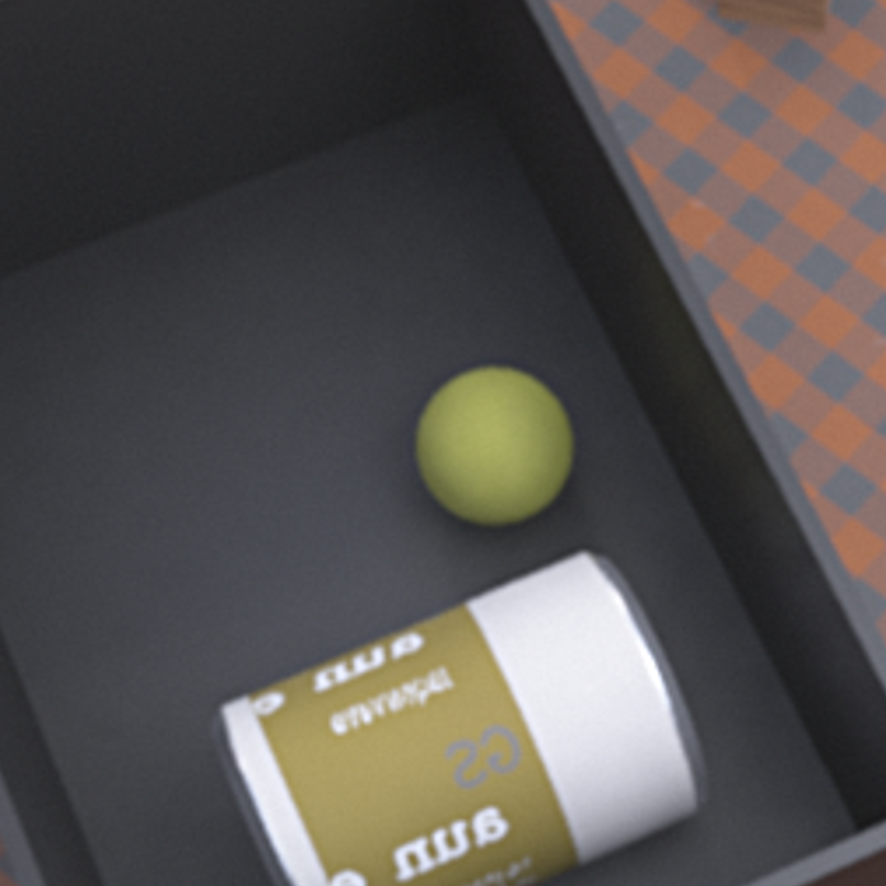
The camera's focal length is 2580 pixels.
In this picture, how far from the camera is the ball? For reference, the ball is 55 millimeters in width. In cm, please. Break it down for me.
True span ≈ 5.5 cm (given)
Edges: (440, 393), (549, 502)
Span in pixels = √((549 − 440)² + (502 − 393)²) = 154 px
Depth = focal length × true span ÷ span in pixels = 2580 × 5.5 ÷ 154 = 92.1 cm
